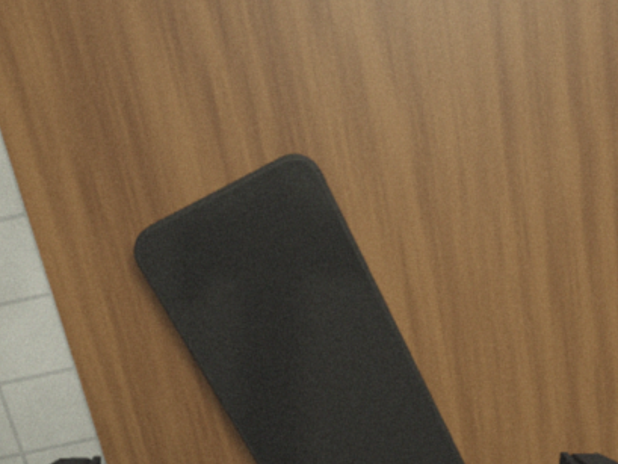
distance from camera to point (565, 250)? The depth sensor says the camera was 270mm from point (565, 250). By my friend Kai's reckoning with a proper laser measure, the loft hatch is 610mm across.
270mm
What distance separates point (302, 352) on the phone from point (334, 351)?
15mm
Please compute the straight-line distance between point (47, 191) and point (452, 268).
186mm
